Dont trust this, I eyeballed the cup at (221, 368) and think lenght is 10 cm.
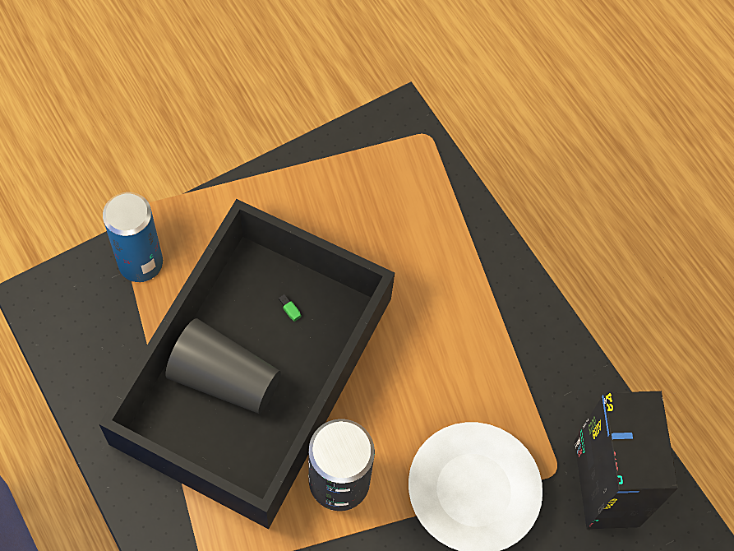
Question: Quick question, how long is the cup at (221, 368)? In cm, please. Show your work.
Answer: Depth ≈ 139.0 cm
Opposite edges: (175, 344), (272, 393)
Size in the image = √((272 - 175)² + (393 - 344)²) = 109 px
Focal length ≈ 1290 px
Physical size = depth · size in the image / focal length = 139.0 · 109 / 1290 = 11.7 cm
